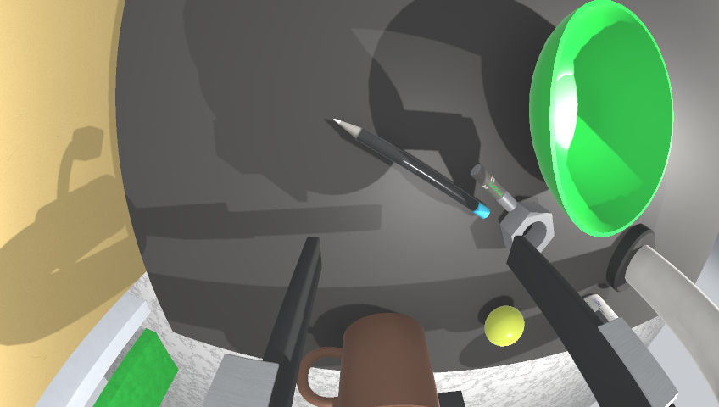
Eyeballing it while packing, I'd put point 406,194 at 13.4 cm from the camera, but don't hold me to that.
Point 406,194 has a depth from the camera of 17.6 cm.
